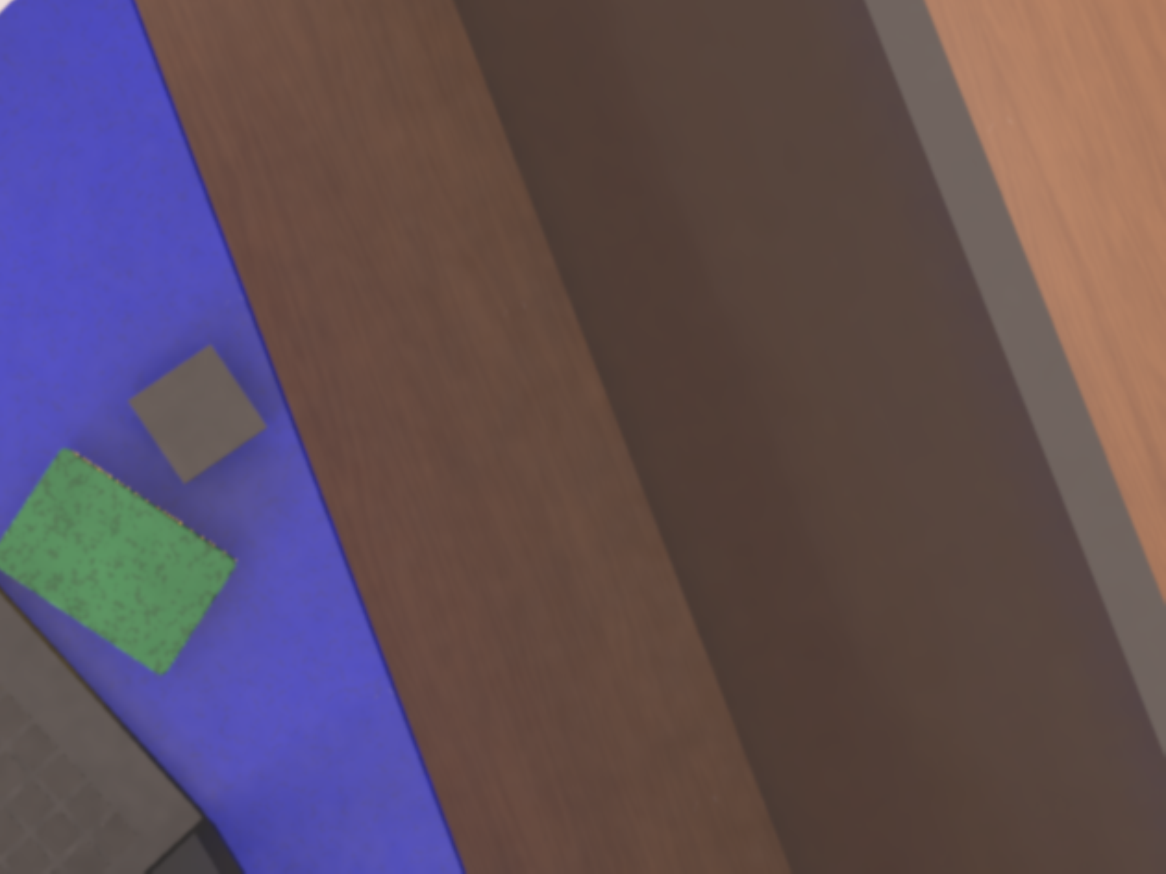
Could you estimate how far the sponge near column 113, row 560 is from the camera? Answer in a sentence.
Along the camera's viewing axis, the sponge near column 113, row 560 is 175 cm out.

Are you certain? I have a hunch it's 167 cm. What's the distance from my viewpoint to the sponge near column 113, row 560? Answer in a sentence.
The distance between the lens and the sponge near column 113, row 560 is 175 cm.

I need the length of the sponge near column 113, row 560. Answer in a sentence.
The true length of the sponge near column 113, row 560, not its pixel size, is 10 cm.

